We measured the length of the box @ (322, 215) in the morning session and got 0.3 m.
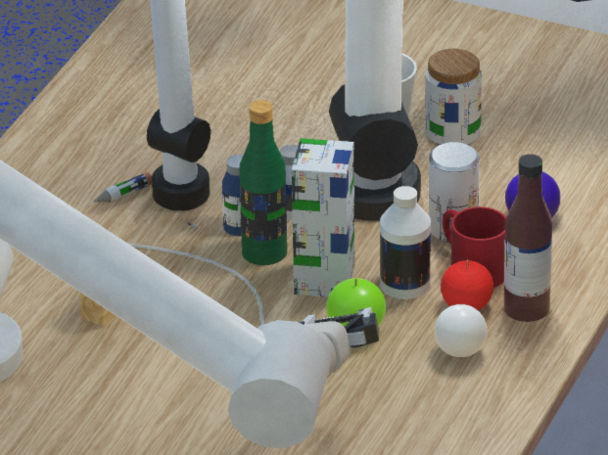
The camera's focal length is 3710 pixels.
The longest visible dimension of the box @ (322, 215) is 0.3 m.
